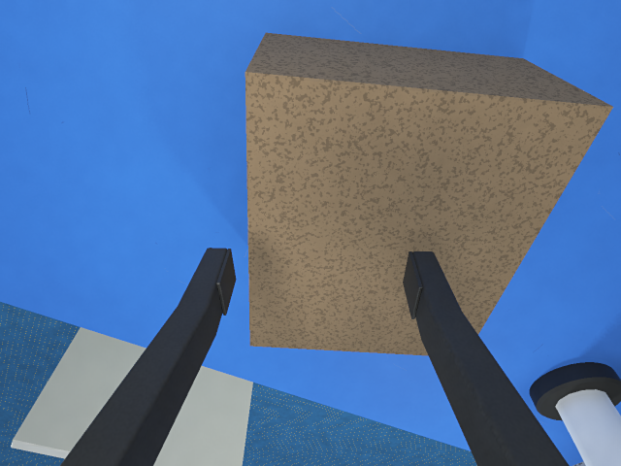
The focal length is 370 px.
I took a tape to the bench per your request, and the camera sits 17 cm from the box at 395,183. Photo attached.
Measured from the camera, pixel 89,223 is 28.6 cm away.
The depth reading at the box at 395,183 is 17 cm.
